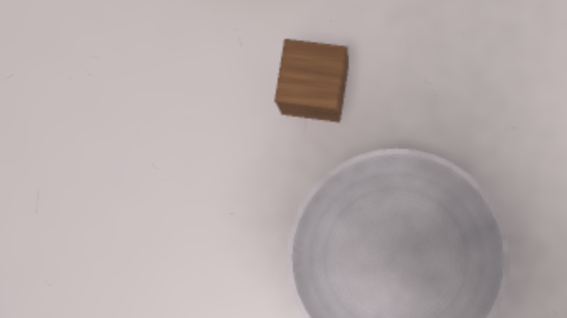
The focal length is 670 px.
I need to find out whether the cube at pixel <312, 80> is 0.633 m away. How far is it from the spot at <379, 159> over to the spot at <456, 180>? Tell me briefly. Around 0.041 m, point to point.
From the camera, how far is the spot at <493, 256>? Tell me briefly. Roughly 0.341 m.
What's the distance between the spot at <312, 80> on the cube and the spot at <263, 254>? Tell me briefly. Approximately 0.1 m.
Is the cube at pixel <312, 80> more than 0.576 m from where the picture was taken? no
